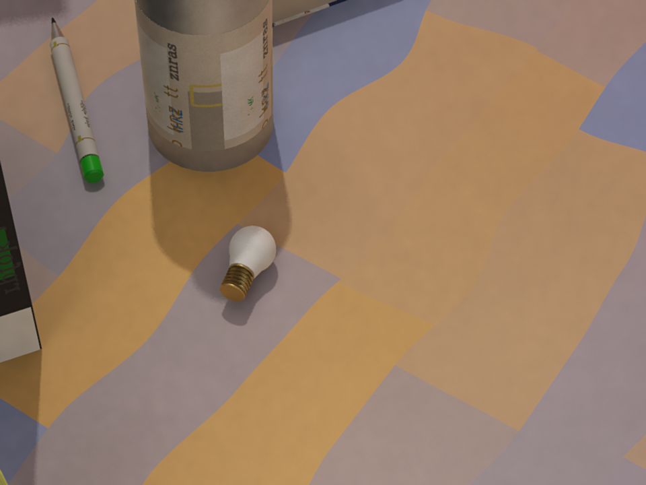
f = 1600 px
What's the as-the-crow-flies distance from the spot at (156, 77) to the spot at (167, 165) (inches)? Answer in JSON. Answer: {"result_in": 2.1}
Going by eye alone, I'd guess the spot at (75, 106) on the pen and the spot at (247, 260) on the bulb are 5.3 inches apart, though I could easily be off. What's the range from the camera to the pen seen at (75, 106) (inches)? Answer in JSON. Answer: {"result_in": 29.5}
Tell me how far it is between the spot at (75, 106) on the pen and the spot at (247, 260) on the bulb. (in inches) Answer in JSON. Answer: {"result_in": 4.9}
